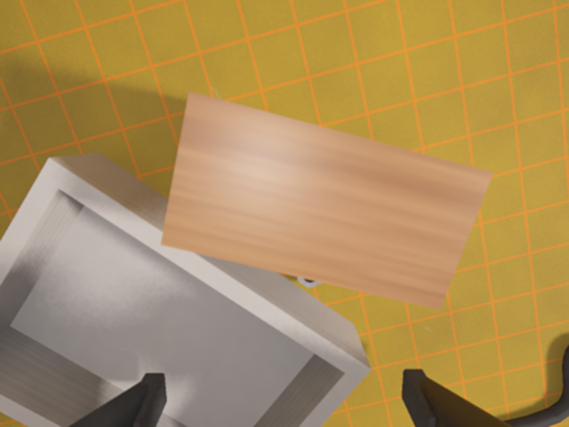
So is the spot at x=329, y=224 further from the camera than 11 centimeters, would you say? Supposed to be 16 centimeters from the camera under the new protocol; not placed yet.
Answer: No
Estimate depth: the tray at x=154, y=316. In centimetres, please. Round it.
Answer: 14
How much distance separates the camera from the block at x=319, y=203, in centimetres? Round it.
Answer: 8
